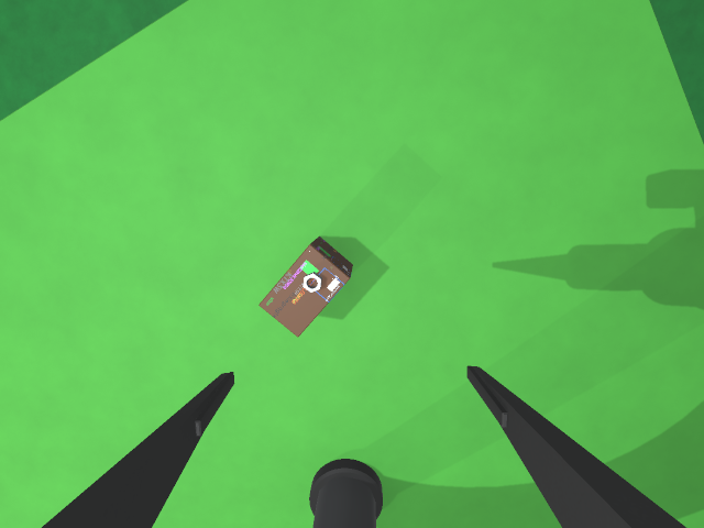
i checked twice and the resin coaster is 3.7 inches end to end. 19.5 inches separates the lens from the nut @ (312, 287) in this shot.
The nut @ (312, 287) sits 19.5 inches from the camera.
